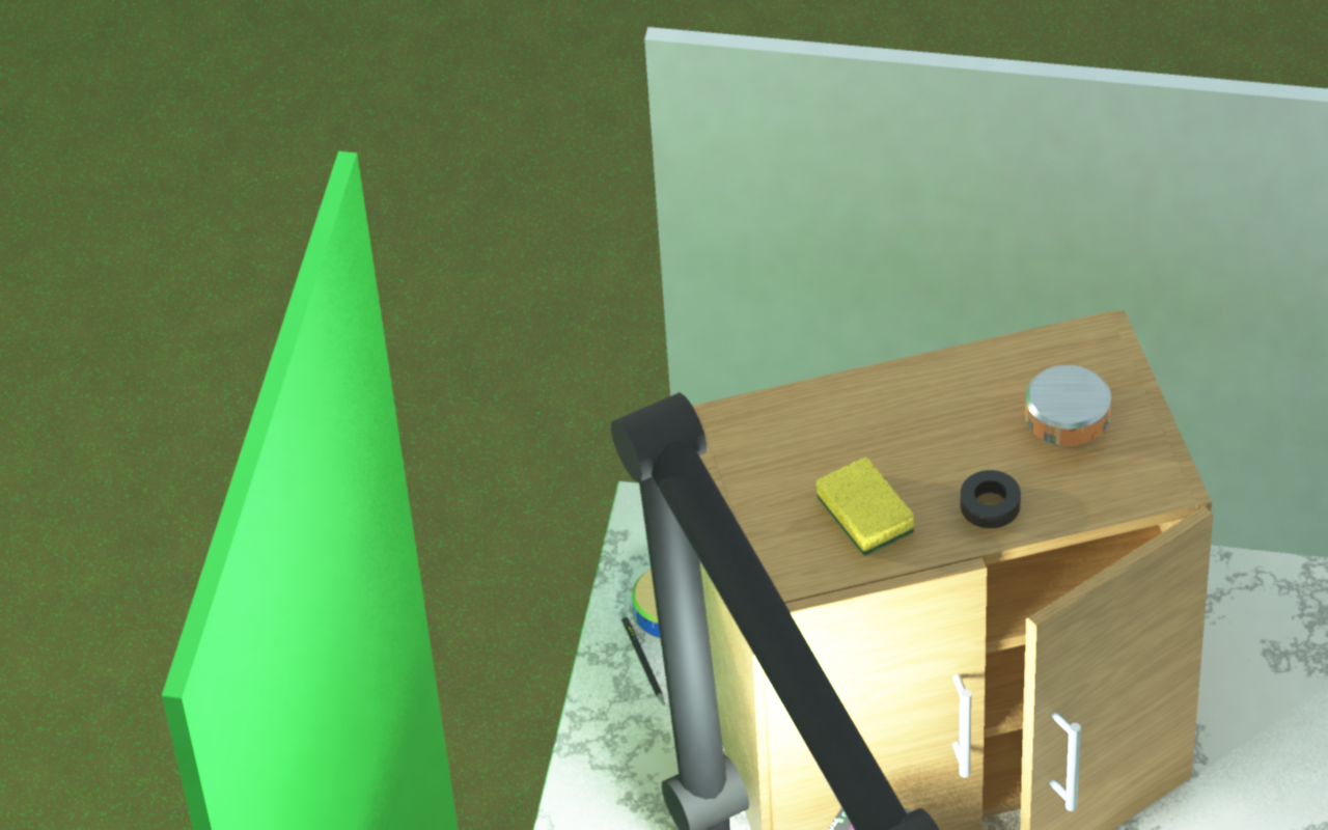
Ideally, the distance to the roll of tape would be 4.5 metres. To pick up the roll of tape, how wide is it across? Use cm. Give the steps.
Distance from the camera ≈ 401.7 cm
Edges: (960, 499), (1020, 499)
Apparent size = 1020 − 960 = 60 px
Focal length ≈ 4090 px
Real size = distance from the camera × apparent size ÷ focal length = 401.7 × 60 ÷ 4090 = 5.9 cm
